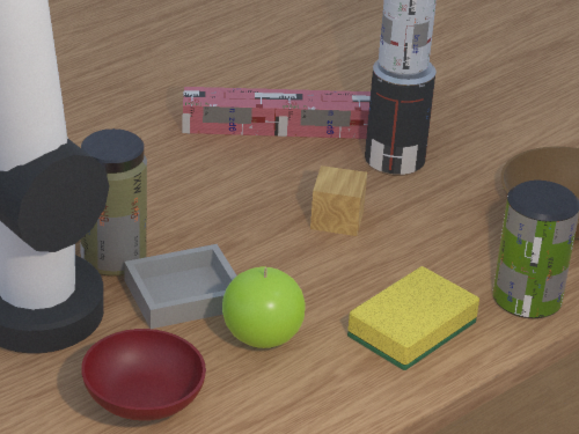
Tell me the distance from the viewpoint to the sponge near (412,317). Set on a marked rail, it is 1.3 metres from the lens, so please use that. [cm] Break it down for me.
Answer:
Depth = 130.0 cm, as given
Answer: 130.0 cm
